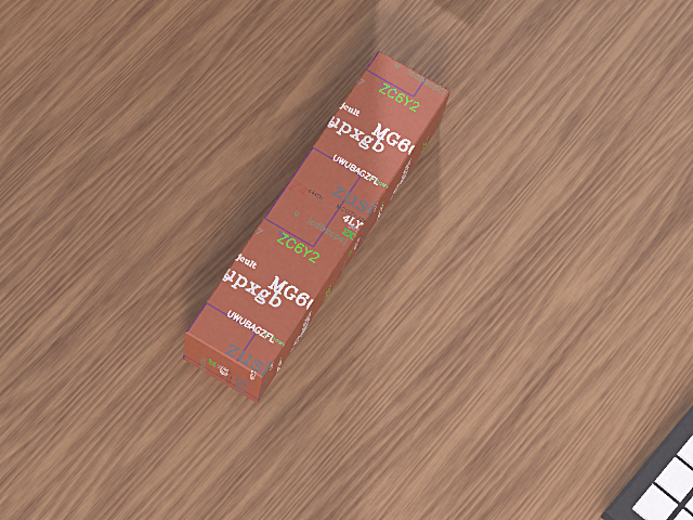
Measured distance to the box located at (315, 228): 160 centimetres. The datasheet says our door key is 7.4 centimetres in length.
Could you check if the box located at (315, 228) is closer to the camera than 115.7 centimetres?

no

